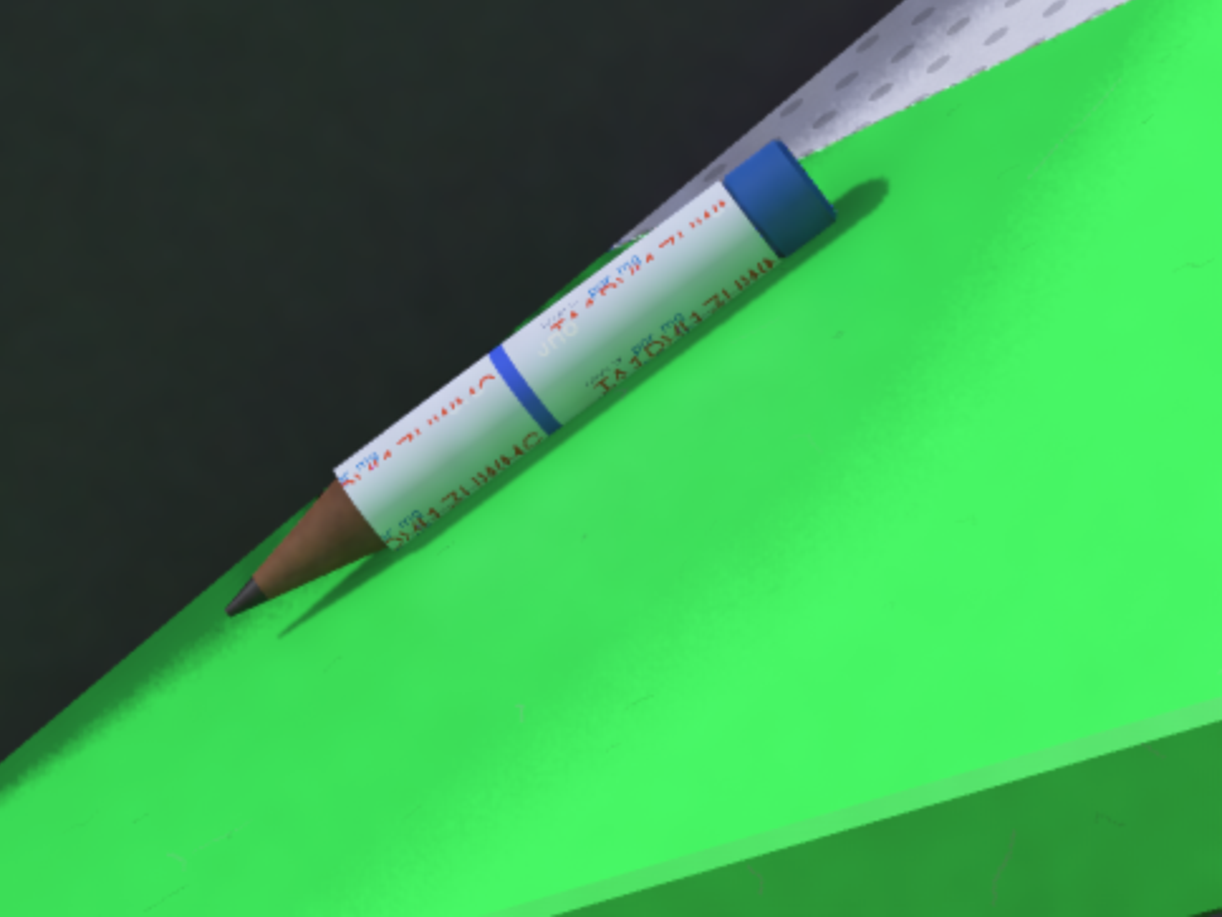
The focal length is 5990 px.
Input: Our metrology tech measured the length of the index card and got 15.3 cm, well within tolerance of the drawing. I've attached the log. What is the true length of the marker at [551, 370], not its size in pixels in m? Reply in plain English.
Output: That's around 0.118 metres.
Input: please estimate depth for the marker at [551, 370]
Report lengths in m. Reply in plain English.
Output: Its depth is about 0.964 metres.
